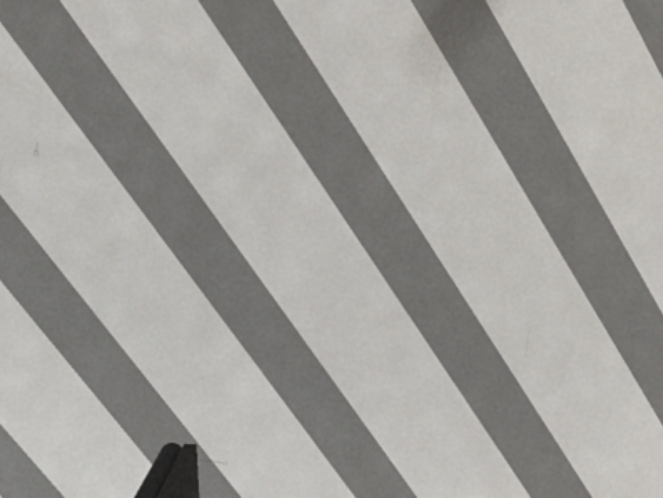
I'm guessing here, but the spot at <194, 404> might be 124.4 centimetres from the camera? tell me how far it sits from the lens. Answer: around 13.5 centimetres
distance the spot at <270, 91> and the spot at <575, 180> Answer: around 5.9 centimetres
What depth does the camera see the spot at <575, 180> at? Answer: around 12.2 centimetres
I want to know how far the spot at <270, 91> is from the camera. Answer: around 11.9 centimetres
